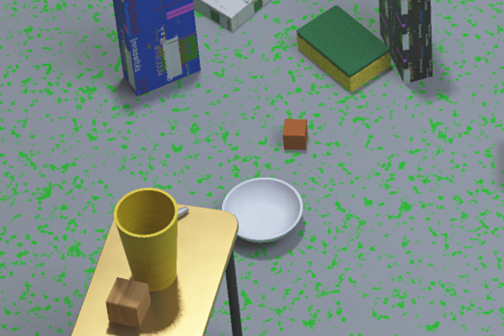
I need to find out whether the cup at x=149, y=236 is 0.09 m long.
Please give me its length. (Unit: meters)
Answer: 0.1 m.
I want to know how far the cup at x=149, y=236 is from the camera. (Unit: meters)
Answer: 2.88 m.
